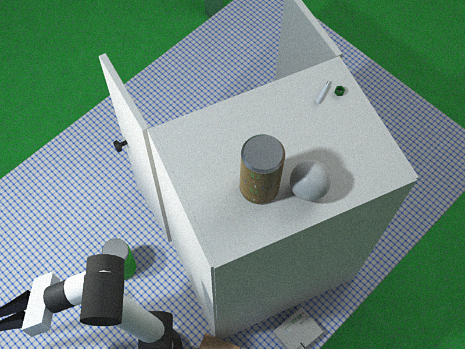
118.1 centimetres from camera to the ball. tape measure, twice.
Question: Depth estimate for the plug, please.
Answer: About 134.8 centimetres

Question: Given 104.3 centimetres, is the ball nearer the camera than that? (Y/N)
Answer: N

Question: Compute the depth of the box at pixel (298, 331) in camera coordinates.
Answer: About 177.6 centimetres

